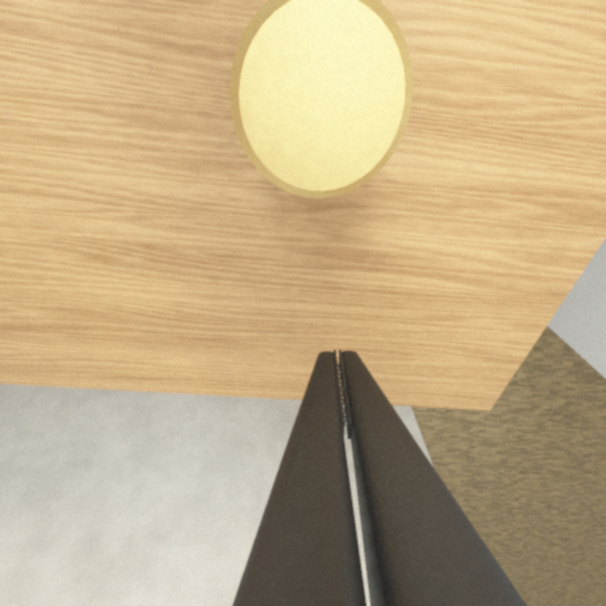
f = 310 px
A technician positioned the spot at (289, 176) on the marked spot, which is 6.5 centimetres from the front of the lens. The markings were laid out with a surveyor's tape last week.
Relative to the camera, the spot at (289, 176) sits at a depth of 6.5 centimetres.
